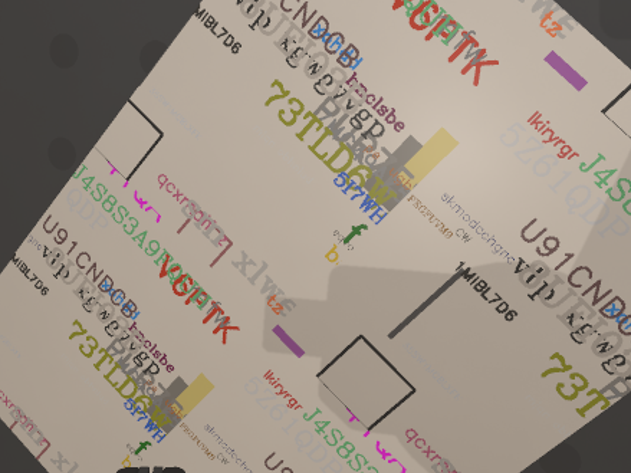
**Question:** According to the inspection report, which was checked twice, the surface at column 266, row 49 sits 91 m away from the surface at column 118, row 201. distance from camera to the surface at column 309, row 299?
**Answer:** 266 millimeters.

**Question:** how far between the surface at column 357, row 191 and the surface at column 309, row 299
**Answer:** 47 millimeters.

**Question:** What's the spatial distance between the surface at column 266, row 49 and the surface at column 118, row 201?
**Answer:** It looks closer to 91 millimeters, so I'd double-check that 91 m.

